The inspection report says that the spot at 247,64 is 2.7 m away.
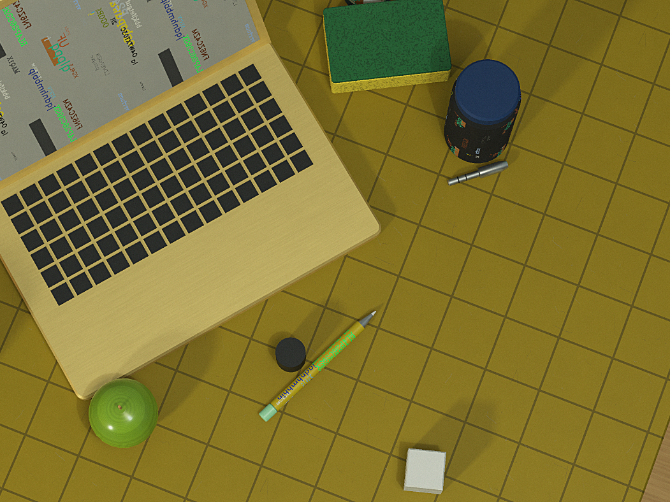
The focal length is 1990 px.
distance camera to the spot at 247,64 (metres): 2.7
